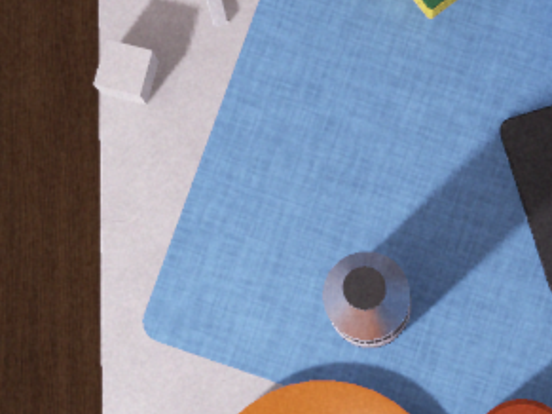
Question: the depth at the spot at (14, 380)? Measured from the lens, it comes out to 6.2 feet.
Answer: You said it's 6.2 feet.

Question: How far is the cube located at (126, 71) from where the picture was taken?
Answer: The camera is 4.1 feet from the cube located at (126, 71).

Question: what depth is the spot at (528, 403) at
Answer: The camera is 3.7 feet from the spot at (528, 403).

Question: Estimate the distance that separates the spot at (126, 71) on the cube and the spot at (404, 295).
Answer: 0.9 feet

